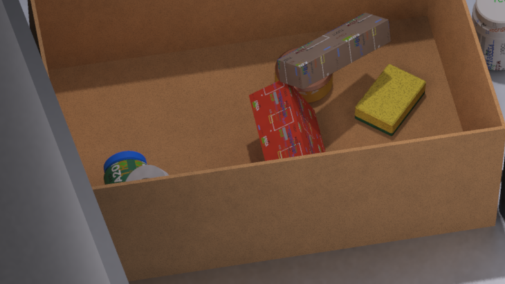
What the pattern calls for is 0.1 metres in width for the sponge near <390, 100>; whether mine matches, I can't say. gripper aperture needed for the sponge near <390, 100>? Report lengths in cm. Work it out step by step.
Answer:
Distance ≈ 417.7 cm
Edges: (371, 85), (408, 113)
Size in pixels = √((408 - 371)² + (113 - 85)²) = 46 px
Focal length ≈ 2890 px
Physical size = distance × size in pixels / focal length = 417.7 × 46 / 2890 = 6.6 cm
